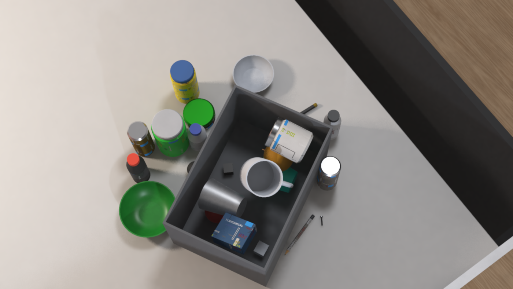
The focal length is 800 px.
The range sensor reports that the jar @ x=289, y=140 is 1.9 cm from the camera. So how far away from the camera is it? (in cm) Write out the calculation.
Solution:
1.9 cm can't be right, so I'll go by the picture.
Physical size ~ 9.6 cm
Endpoints: (270, 131), (307, 149)
Apparent size = sqrt((307 - 270)**2 + (149 - 131)**2) = 41 px
Distance = focal length * physical size / apparent size = 800 * 9.6 / 41 = 187.3 cm
